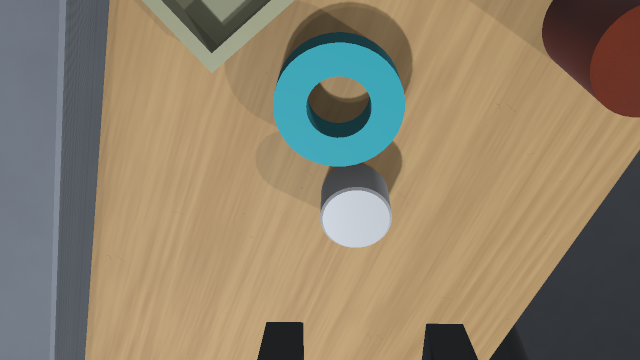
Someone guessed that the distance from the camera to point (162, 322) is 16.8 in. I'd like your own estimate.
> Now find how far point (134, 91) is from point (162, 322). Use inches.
6.2 in
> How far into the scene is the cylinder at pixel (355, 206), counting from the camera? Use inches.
11.8 in
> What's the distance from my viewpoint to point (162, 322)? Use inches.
14.8 in
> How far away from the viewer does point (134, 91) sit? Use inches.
11.9 in
